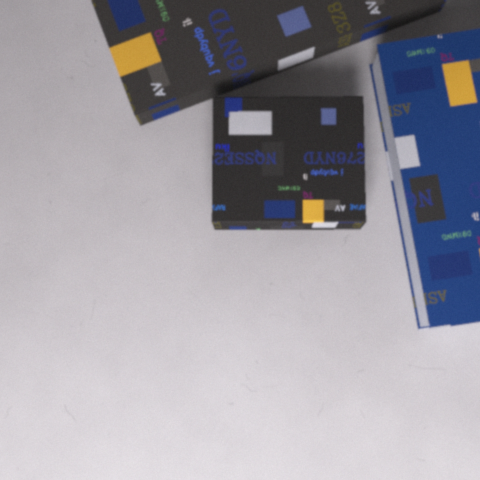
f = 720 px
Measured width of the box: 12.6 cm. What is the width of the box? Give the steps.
Actual span = 12.6 cm (from the question)
There's nothing to calculate: the width is 12.6 cm.
